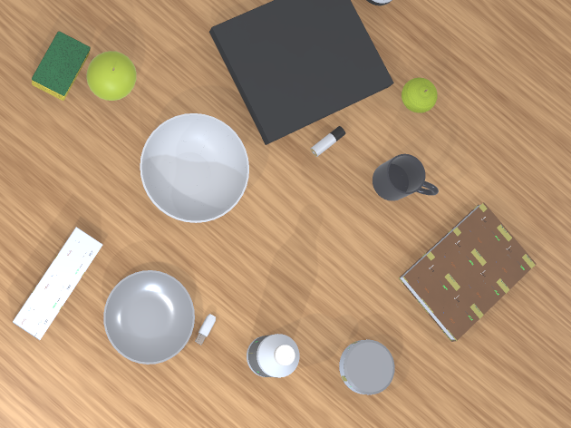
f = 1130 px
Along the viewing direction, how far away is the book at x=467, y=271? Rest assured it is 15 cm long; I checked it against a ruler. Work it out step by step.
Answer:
Physical size = 15.0 cm (as stated)
Opposite edges: (426, 310), (509, 233)
Apparent size = √((509 - 426)² + (310 - 233)²) = 113 px
Distance = focal length × physical size / apparent size = 1130 × 15.0 / 113 = 150.0 cm
